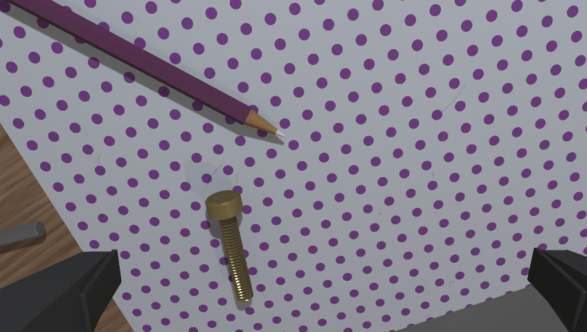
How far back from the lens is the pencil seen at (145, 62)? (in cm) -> 16.3 cm
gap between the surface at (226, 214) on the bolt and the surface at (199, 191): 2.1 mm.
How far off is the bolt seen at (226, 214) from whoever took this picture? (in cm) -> 17.8 cm
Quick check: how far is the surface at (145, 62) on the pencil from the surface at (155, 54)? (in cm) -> 0.8 cm
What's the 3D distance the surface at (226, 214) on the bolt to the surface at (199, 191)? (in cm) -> I think there's been a mix-up: it looks like 2.1 cm, not 2.1 mm.
